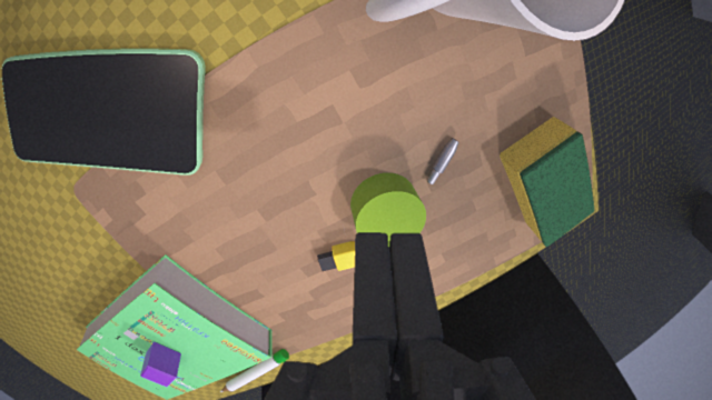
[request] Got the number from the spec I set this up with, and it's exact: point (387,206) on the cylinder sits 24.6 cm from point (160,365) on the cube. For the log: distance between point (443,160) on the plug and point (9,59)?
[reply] 32.6 cm
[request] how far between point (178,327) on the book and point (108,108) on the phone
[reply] 18.7 cm
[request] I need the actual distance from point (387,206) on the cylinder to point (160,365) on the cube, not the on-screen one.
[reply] 24.6 cm
